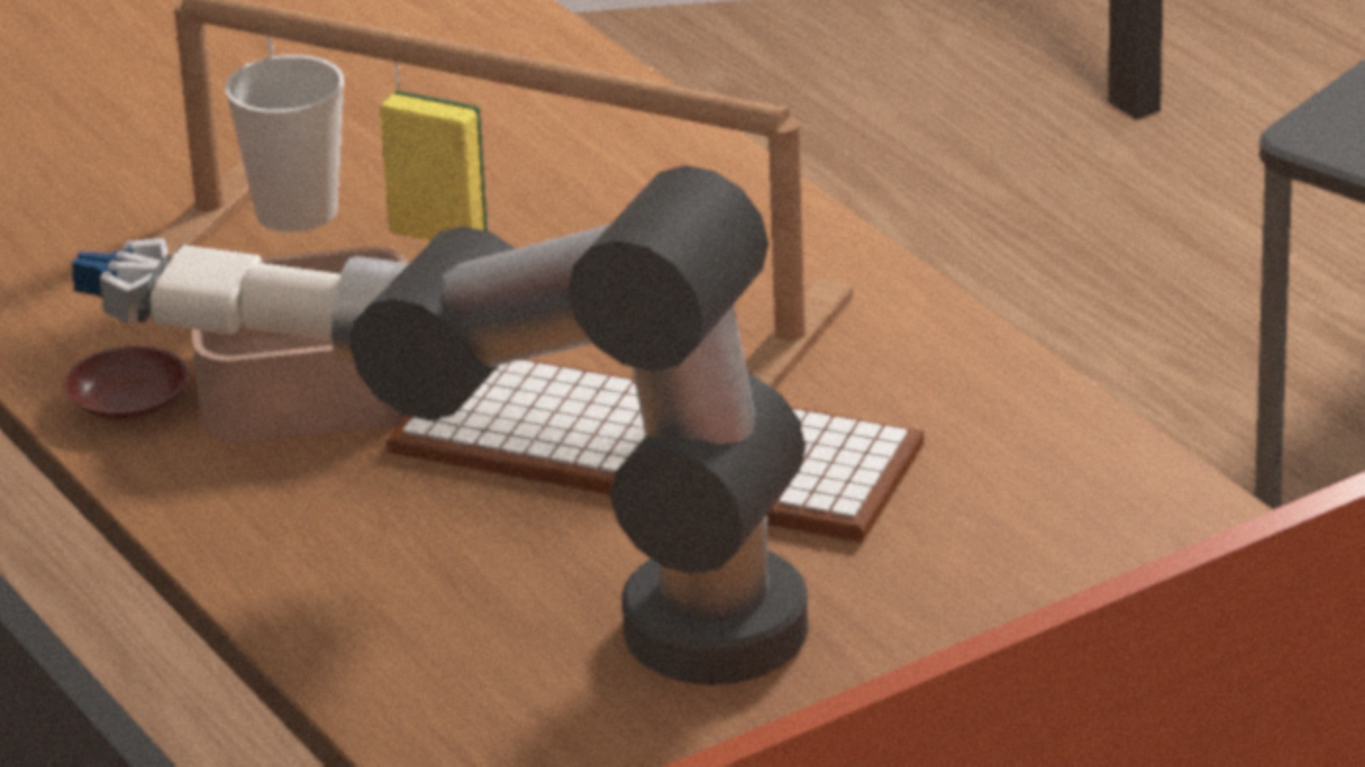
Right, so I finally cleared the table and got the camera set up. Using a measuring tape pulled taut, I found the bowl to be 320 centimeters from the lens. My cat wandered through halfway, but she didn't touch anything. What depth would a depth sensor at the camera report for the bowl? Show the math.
Depth = 320.0 cm, as given
No estimate is needed, so the answer is 320.0 cm.
